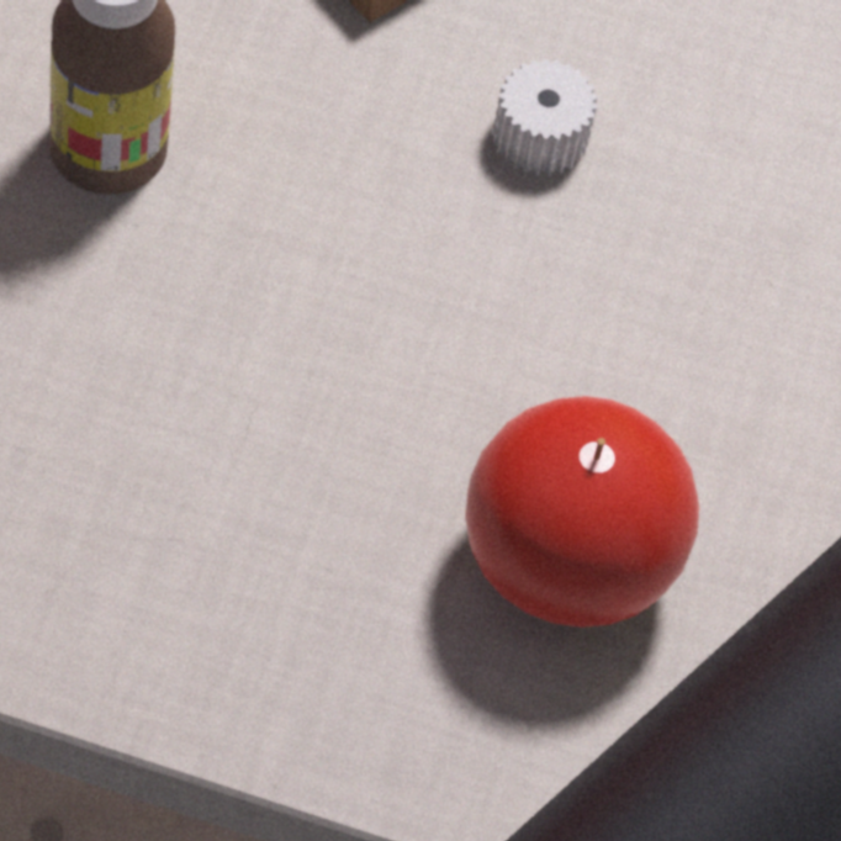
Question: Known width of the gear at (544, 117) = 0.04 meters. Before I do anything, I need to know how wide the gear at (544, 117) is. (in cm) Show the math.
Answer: Actual size ≈ 4.0 cm (your figure)
There's nothing to calculate: the width is 4.0 cm.
